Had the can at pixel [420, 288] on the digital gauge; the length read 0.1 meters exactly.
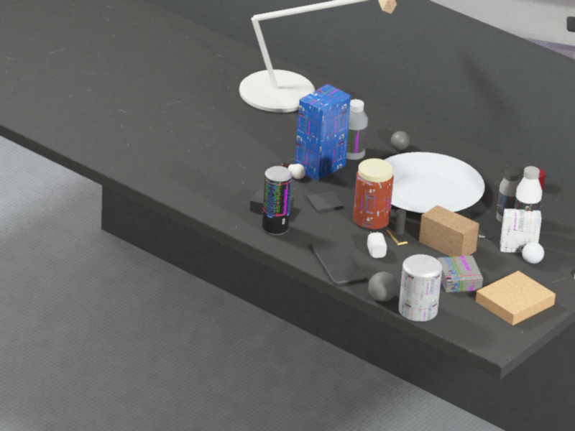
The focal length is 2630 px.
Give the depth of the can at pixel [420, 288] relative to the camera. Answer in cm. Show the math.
Actual size = 10.0 cm, as given
Edges: (417, 321), (423, 255)
Apparent size = √((423 − 417)² + (321 − 255)²) = 66 px
Depth = focal length × actual size ÷ apparent size = 2630 × 10.0 ÷ 66 = 398.5 cm
